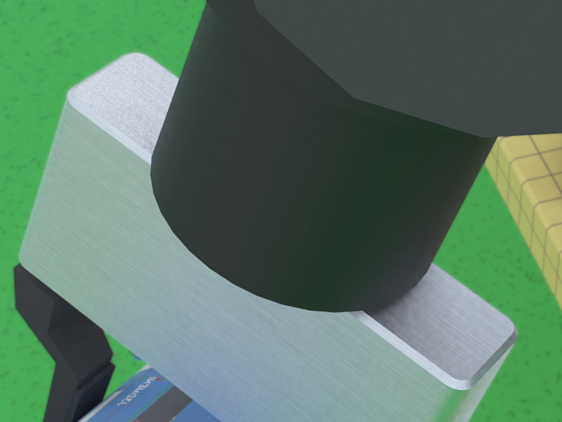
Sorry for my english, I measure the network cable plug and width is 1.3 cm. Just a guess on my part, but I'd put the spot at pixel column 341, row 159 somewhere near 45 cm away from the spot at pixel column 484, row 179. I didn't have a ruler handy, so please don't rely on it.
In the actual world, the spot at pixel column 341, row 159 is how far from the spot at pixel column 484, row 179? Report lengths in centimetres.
153.8
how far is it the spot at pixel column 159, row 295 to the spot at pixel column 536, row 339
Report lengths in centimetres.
133.2
